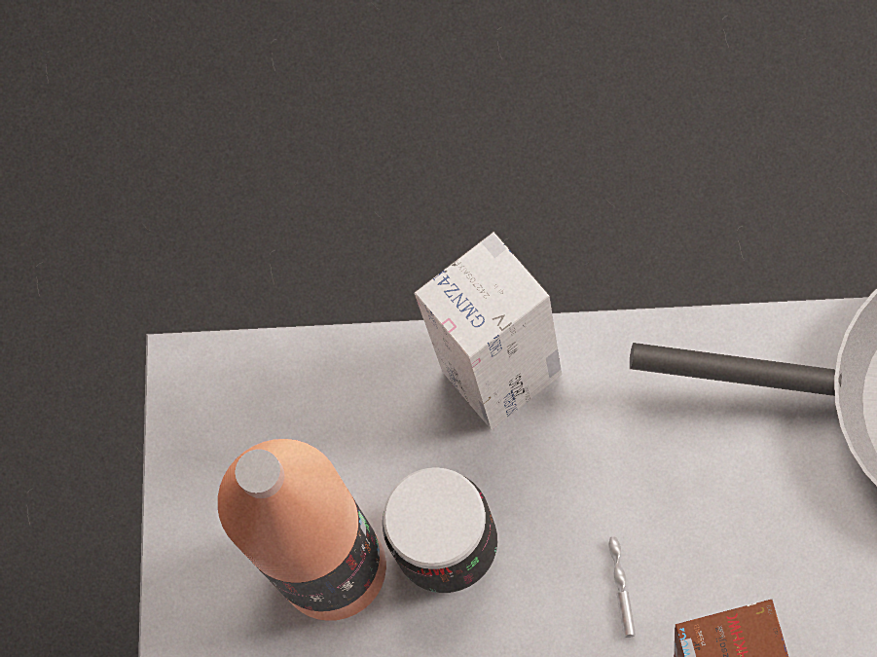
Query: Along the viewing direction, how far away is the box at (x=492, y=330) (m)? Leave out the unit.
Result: 1.45
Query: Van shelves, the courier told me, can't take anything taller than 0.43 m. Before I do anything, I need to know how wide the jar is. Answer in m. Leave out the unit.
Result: 0.08
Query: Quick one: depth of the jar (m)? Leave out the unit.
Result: 1.51
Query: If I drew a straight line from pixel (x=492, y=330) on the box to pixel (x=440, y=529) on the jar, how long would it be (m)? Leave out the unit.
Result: 0.17
